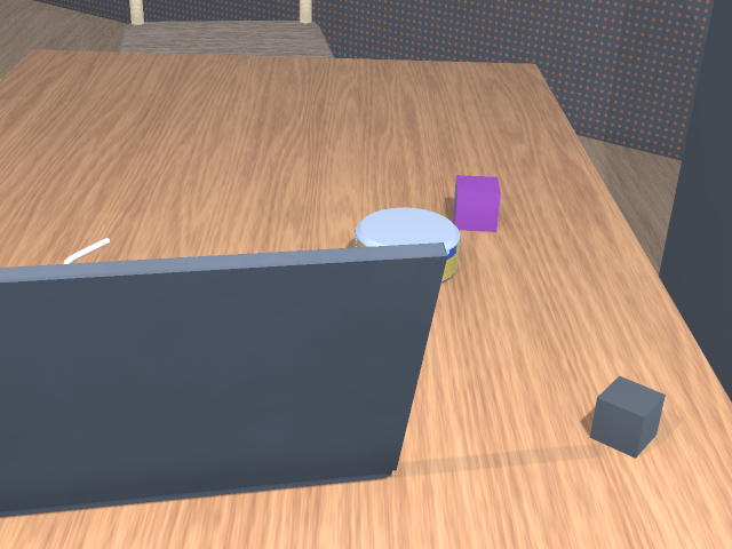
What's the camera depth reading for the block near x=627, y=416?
I'd say 57.4 centimeters.

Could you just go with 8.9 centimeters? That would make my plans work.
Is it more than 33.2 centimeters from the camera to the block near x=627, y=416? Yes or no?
Yes.

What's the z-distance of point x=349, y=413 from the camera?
Close to 49.8 centimeters.

